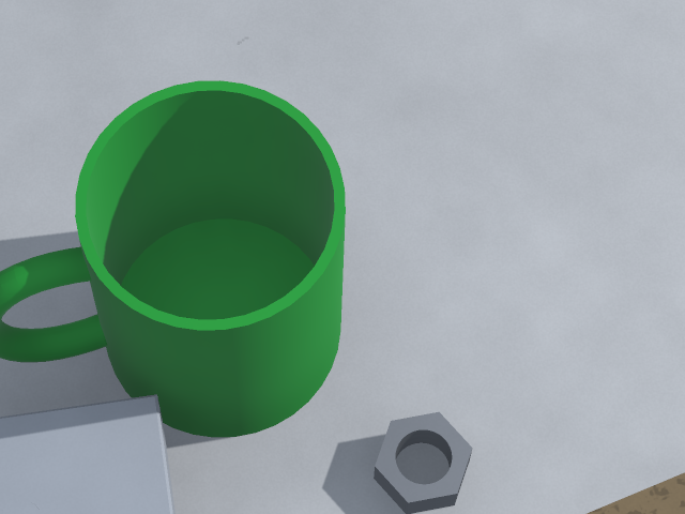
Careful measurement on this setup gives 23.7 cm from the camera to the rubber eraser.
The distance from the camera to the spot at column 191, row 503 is 69.9 cm.
